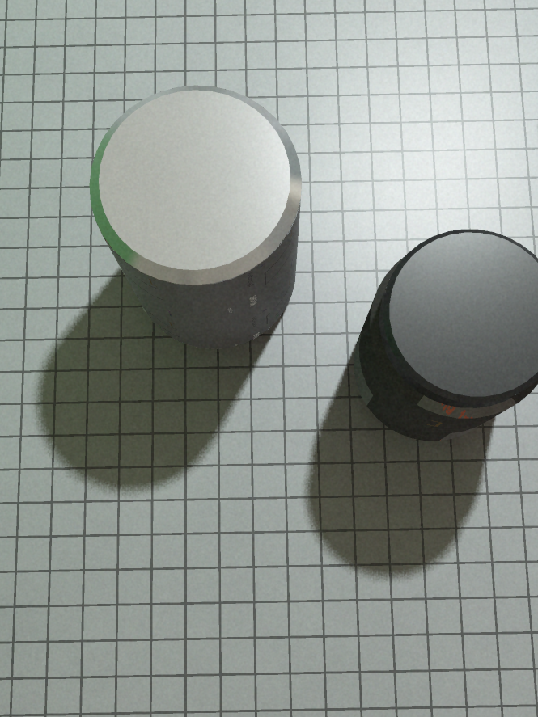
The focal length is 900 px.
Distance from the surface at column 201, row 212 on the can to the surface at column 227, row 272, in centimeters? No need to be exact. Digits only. 2
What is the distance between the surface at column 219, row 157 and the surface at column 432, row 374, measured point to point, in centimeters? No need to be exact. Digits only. 10
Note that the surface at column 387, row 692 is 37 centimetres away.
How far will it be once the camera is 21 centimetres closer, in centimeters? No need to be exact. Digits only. 16
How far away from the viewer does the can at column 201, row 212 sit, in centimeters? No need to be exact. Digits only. 30
